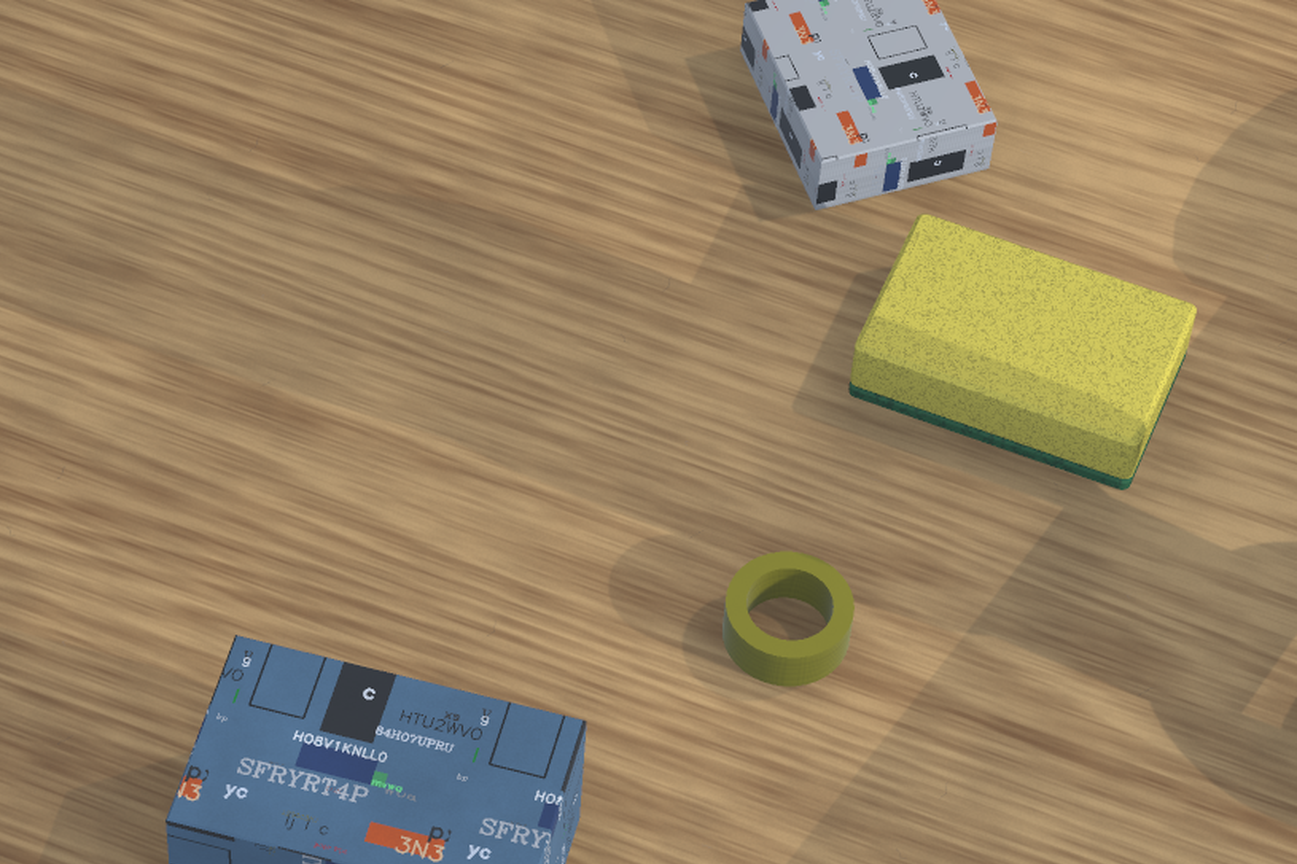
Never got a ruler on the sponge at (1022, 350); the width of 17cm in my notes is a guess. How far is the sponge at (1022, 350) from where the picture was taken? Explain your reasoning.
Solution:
True span ≈ 7.8 cm
Edge pixels: (987, 443), (1052, 257)
Apparent span = √((1052 − 987)² + (443 − 257)²) = 197 px
Focal length ≈ 4350 px
Depth = focal length × true span / apparent span = 4350 × 7.8 / 197 = 172.2 cm
